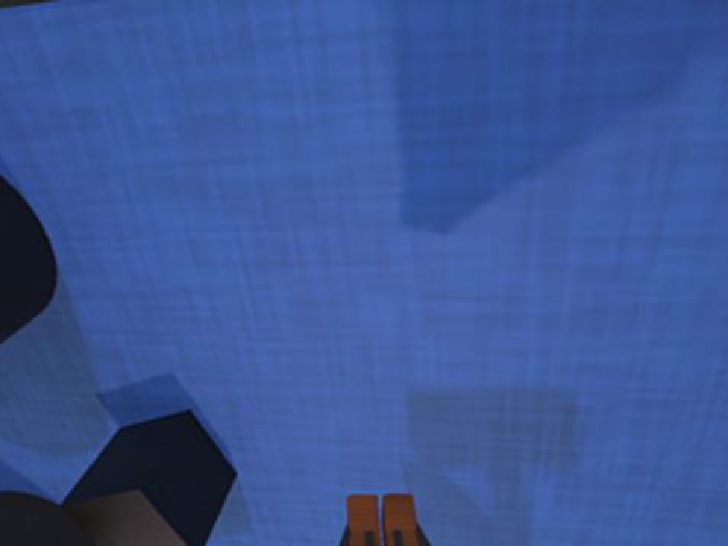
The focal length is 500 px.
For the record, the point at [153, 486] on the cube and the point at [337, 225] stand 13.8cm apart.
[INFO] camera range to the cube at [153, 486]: 21.1cm.
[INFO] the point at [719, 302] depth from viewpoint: 17.9cm.
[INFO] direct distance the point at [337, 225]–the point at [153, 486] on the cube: 13.8cm.
